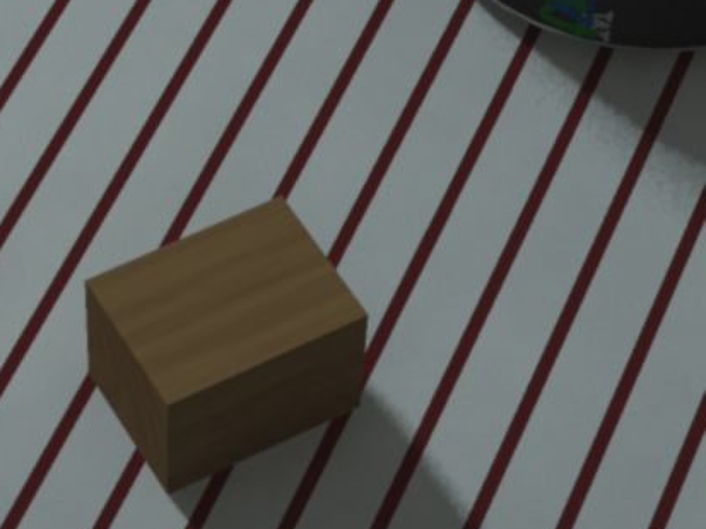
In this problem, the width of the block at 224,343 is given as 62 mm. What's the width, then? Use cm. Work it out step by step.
Actual size ~ 6.2 cm (given)
So the width is 6.2 cm.
